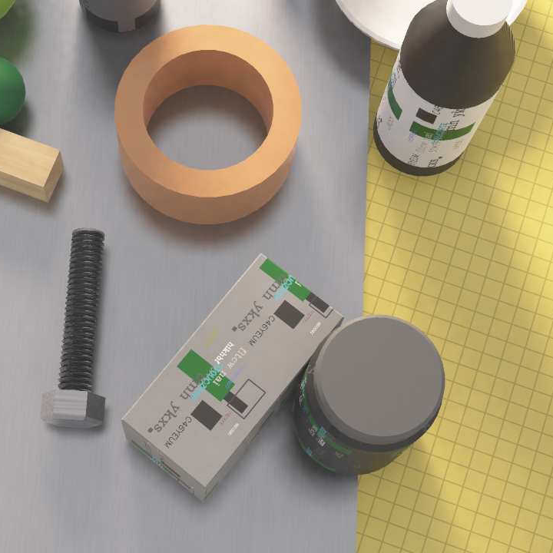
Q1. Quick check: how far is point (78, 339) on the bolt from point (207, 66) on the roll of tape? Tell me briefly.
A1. Estimated: 18.5cm.

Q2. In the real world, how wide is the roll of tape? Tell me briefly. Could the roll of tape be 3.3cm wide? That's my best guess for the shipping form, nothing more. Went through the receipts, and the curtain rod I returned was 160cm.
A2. Around 10.6cm, I'd say.

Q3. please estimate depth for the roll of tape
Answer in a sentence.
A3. The camera is 75.1cm from the roll of tape.

